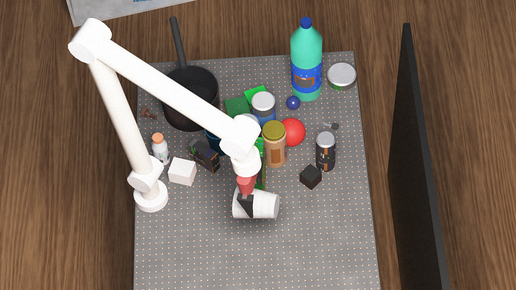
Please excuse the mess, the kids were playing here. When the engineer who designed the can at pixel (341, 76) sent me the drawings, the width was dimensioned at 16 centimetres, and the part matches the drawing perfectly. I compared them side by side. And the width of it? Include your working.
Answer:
Physical size: about 16.0 cm, as given
There's nothing to calculate: the width is 16.0 cm.
